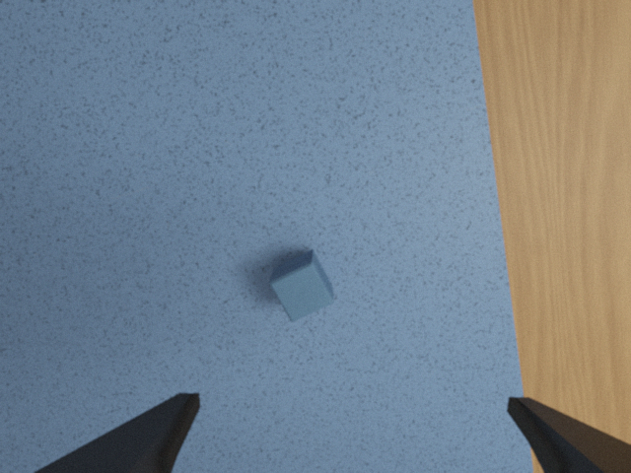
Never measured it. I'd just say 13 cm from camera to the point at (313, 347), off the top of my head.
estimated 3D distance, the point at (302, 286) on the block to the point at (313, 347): 6.3 cm
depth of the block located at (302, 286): 22.5 cm
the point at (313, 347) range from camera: 26.7 cm
